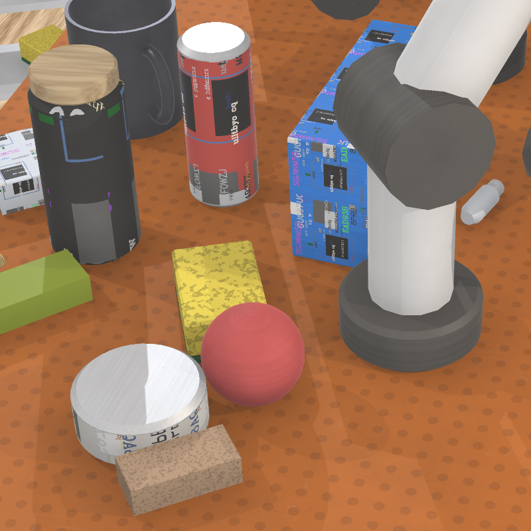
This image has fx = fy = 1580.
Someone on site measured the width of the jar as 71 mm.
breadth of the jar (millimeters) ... 71
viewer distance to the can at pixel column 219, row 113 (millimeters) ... 1253
